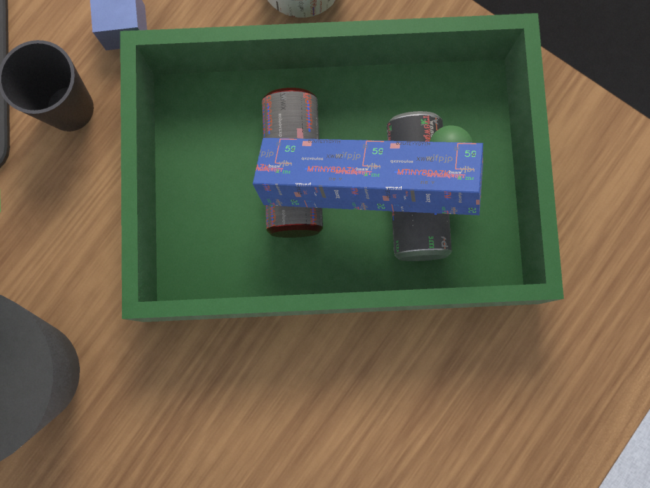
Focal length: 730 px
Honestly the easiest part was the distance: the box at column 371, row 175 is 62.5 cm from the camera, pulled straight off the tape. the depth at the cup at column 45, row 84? 73.9 cm.
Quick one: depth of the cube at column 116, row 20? 72.7 cm.
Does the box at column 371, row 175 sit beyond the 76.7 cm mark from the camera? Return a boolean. False
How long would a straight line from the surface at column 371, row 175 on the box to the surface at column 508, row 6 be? 89.8 cm.
